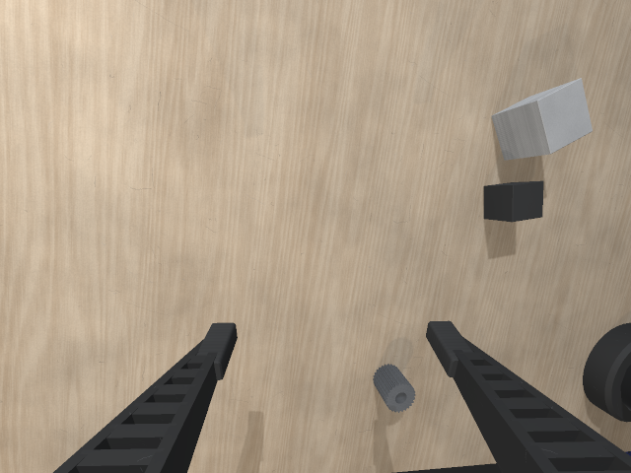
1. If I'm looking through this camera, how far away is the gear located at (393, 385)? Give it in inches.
About 7.5 inches.
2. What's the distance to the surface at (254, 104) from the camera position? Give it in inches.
About 6.5 inches.
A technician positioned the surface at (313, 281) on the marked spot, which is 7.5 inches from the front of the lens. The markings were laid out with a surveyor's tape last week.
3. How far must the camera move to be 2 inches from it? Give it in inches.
5.5 inches.
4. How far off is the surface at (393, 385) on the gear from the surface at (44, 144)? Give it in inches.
About 10.2 inches.
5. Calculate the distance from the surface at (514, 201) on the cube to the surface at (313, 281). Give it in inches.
About 5.8 inches.
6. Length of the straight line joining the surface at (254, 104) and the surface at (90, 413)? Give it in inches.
About 8.7 inches.
